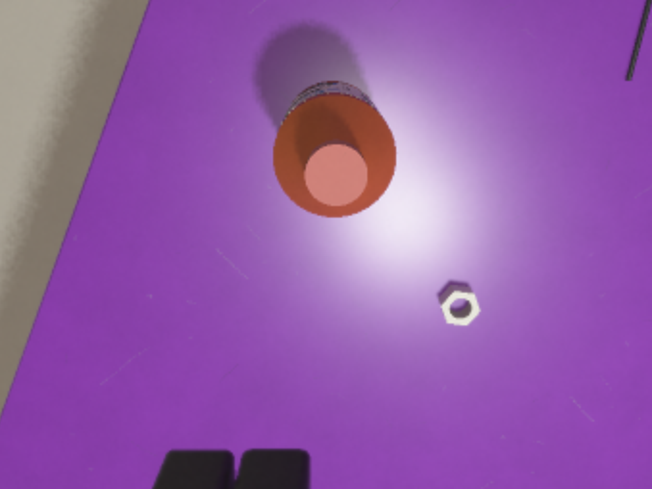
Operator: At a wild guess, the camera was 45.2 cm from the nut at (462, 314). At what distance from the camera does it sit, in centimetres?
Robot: I'd estimate 48 centimeters.
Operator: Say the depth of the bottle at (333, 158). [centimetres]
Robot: Its depth is about 30.1 centimeters.
